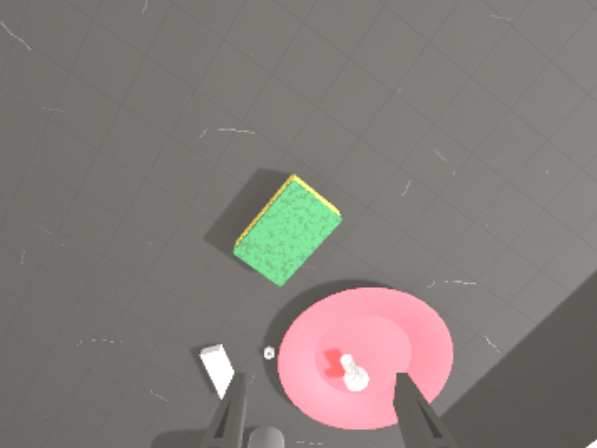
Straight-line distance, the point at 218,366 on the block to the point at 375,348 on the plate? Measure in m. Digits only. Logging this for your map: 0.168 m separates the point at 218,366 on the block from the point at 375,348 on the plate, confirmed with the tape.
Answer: 0.168
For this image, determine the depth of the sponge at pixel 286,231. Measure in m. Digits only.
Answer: 0.305
